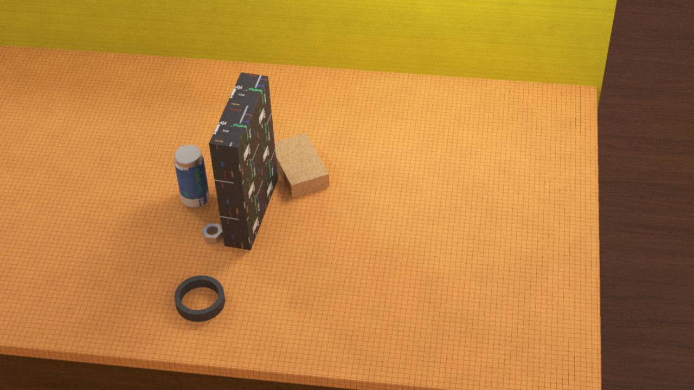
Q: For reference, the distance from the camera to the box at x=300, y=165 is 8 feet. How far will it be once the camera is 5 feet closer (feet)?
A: 3
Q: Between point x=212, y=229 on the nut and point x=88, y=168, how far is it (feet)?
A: 1
